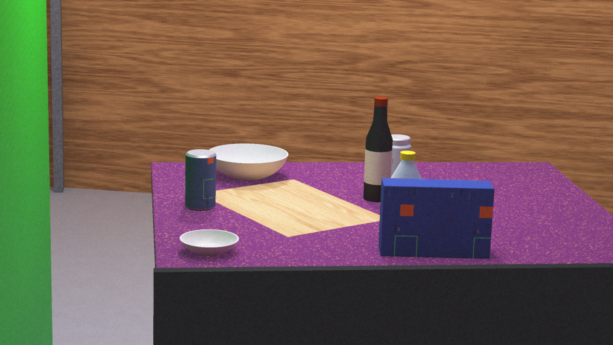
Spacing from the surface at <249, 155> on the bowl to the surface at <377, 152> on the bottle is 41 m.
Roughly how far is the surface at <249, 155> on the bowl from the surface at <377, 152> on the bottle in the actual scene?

About 41 cm, going by the photo. Is 41 m a typo?

